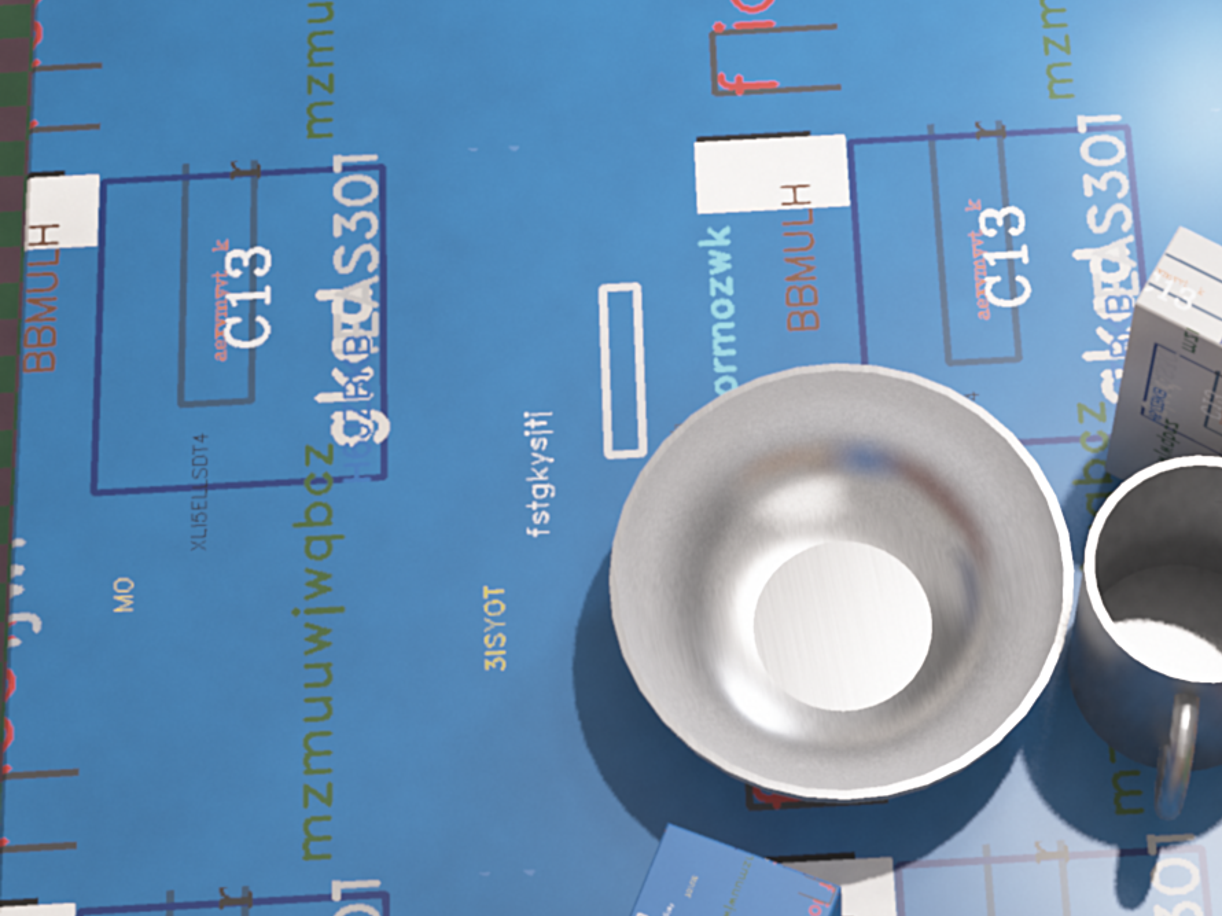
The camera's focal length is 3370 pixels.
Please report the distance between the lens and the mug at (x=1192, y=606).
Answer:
I'd estimate 139 centimetres.
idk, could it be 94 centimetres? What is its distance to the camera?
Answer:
Maybe 139 centimetres.
